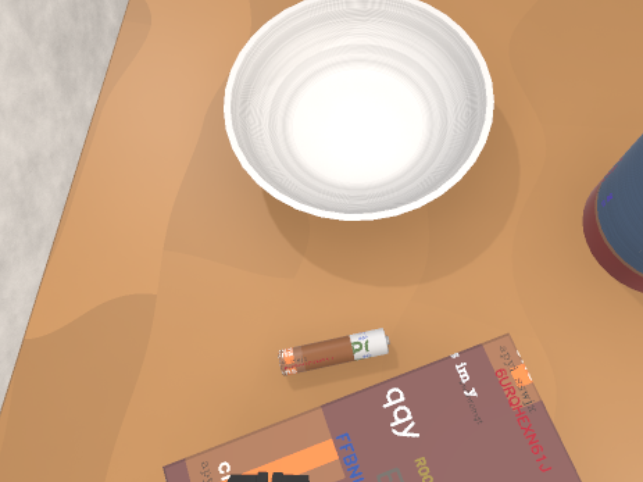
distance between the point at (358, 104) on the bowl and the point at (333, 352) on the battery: 12 cm
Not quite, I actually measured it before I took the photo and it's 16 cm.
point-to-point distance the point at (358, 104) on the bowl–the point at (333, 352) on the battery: 16 cm
